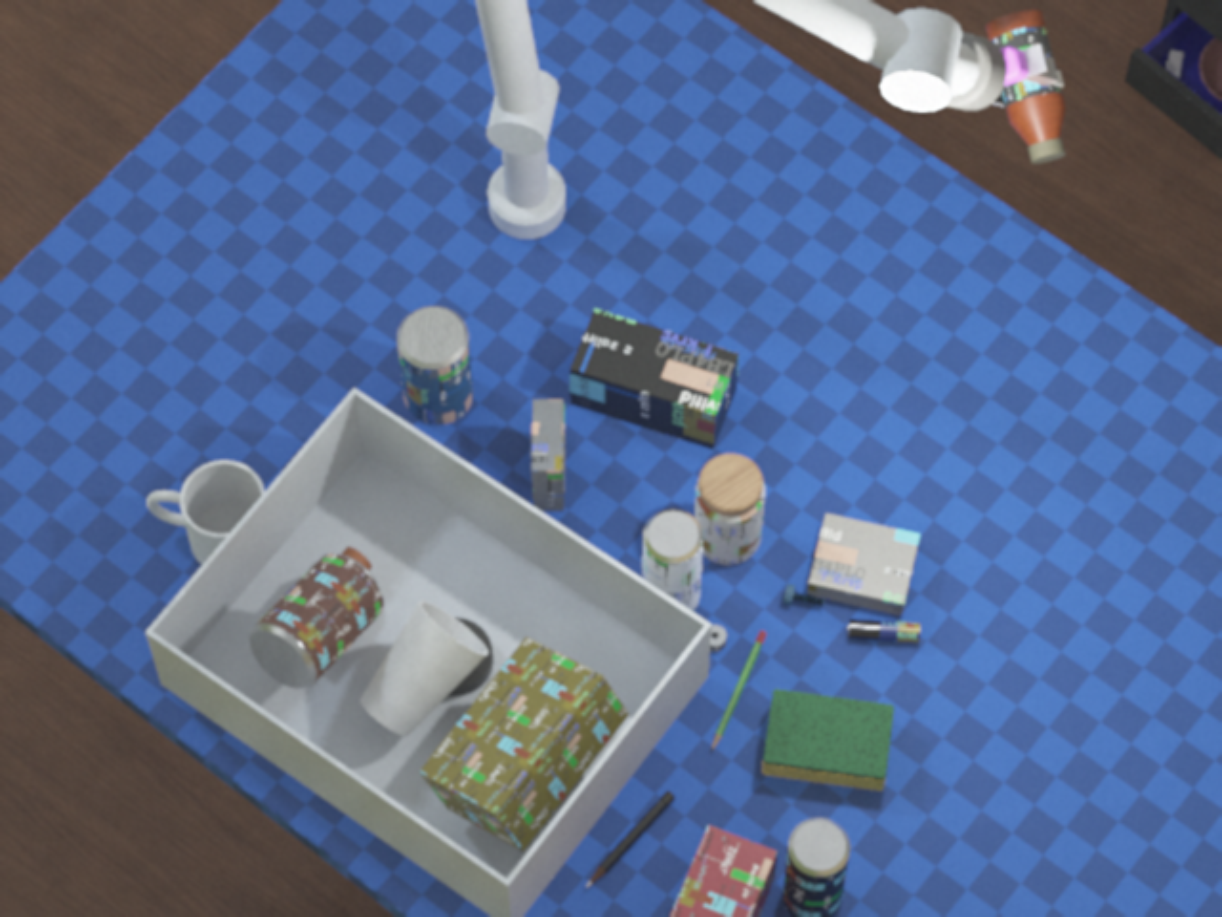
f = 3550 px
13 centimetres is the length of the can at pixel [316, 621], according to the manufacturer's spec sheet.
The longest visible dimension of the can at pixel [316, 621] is 13 centimetres.
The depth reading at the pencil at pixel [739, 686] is 331 centimetres.
